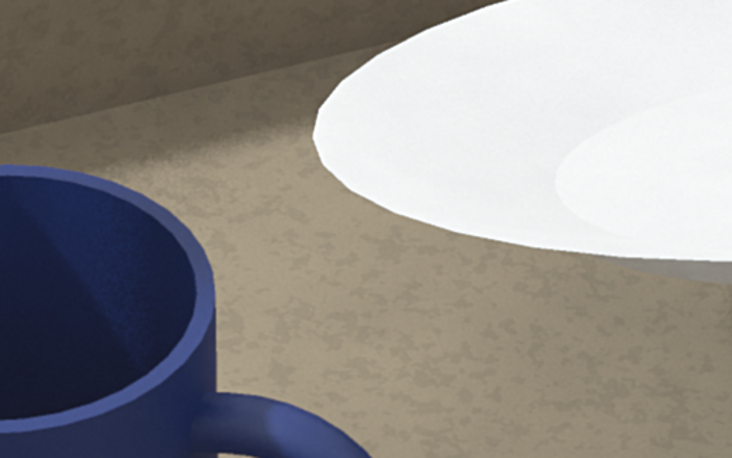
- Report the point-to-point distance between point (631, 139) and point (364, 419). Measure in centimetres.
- 7.4 cm.
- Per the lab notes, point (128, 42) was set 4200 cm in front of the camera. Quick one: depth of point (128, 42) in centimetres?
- I think there's been a mix-up: it looks like 97.9 cm, not 4200 cm.
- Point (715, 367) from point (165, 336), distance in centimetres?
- 14 cm.
